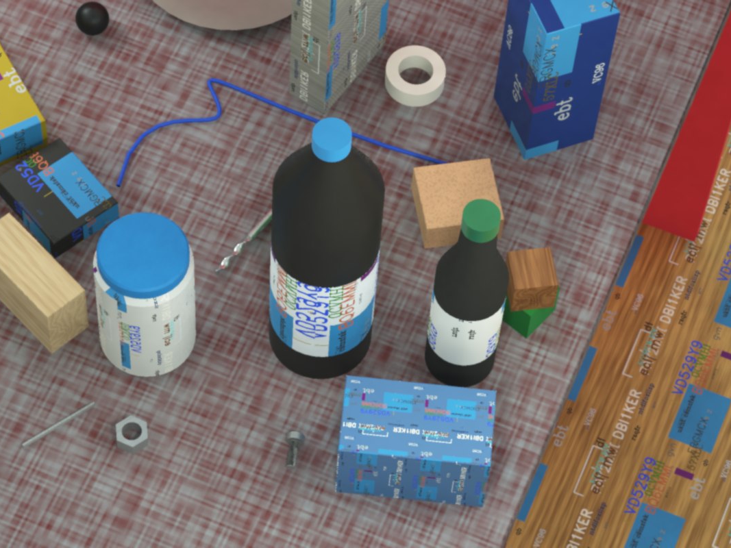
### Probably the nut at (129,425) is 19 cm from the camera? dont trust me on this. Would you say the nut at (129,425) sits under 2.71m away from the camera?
Yes

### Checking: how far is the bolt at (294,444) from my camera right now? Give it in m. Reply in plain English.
It's roughly 2.16m from the lens.

